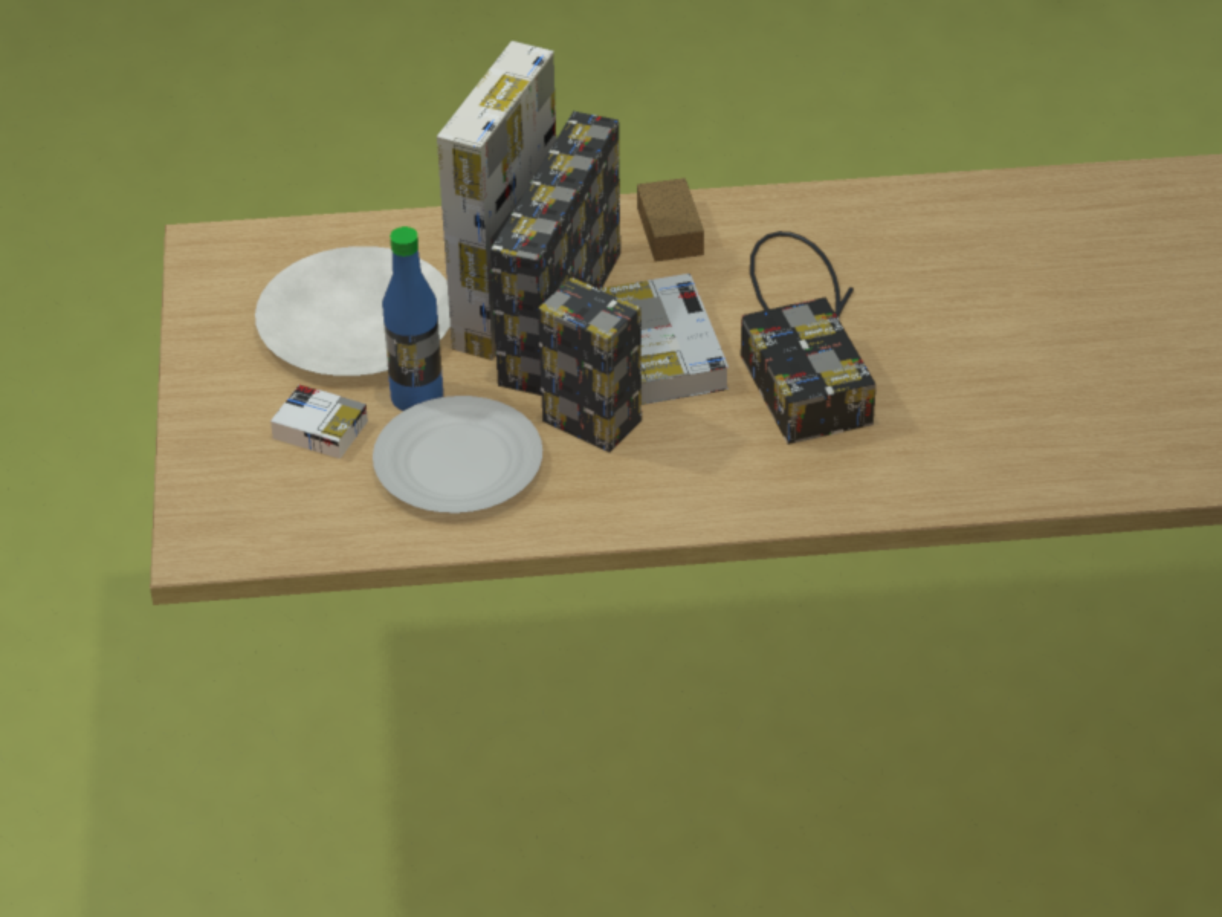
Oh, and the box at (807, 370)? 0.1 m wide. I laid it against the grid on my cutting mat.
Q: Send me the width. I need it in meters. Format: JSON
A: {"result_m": 0.1}
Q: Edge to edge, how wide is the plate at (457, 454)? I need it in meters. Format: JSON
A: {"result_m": 0.16}
